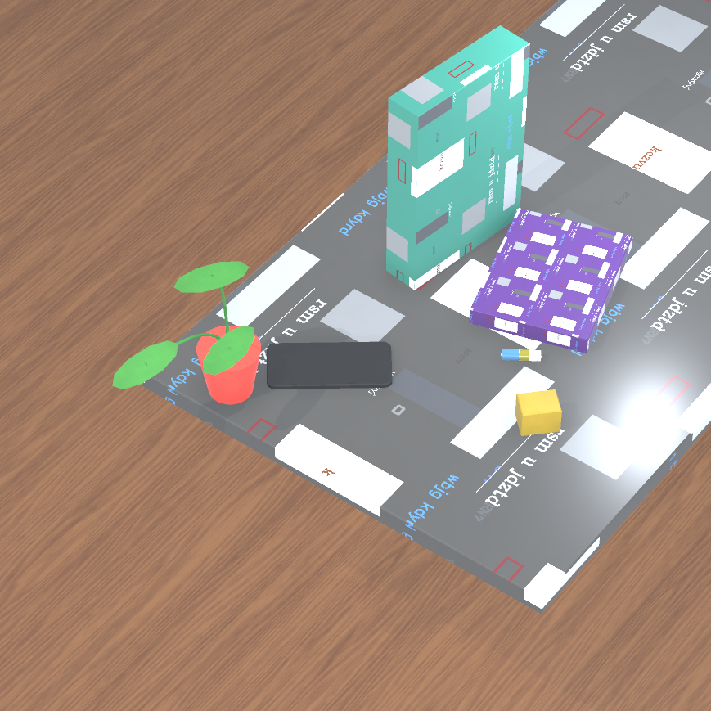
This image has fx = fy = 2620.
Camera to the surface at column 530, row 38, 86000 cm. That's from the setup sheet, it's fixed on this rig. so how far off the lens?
About 380 cm, going by the photo. Is 86000 cm a typo?
